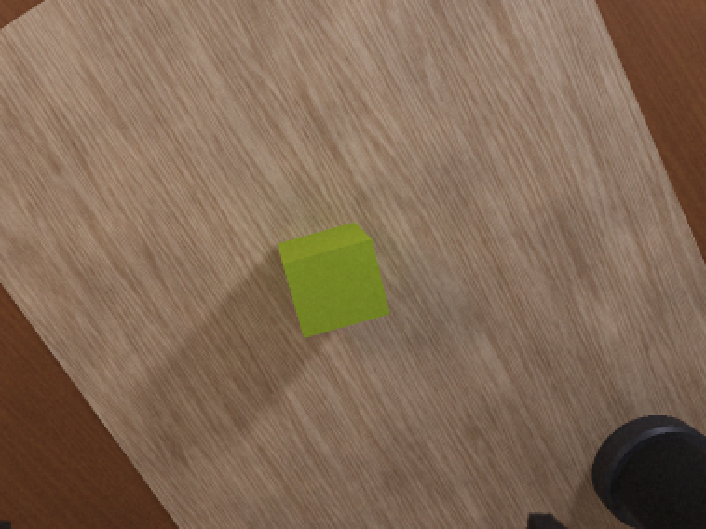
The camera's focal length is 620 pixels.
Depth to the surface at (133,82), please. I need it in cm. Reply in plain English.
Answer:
The surface at (133,82) sits about 38.6 cm away.
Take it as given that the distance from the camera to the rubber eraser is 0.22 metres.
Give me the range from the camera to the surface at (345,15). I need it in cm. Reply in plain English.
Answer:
I'd say 40.1 cm.
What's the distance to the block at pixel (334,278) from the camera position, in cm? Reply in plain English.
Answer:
Roughly 37.9 cm.
